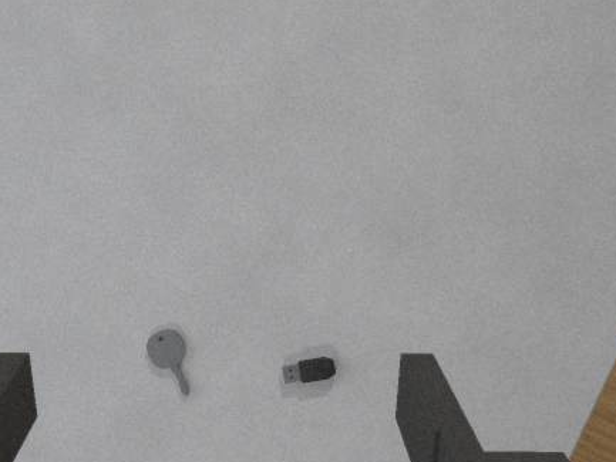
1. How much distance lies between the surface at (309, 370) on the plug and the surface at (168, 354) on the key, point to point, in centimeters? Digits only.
10.2
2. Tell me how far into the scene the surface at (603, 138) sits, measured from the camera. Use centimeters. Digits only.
45.8
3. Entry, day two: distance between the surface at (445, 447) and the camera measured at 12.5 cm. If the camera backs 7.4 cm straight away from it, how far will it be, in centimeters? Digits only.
19.9
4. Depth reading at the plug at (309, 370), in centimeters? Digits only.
44
